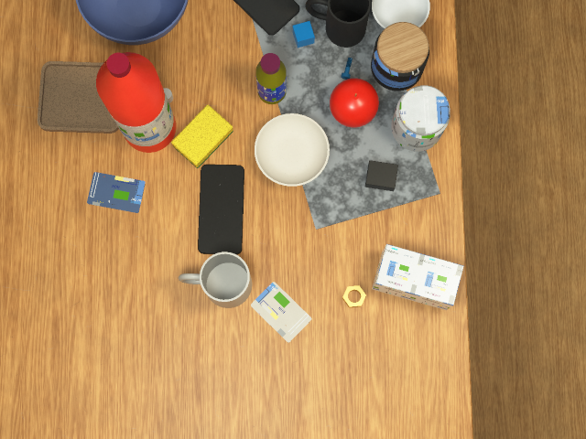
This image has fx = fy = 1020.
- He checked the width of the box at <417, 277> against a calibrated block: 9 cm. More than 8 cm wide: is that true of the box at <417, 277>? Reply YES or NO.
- YES.
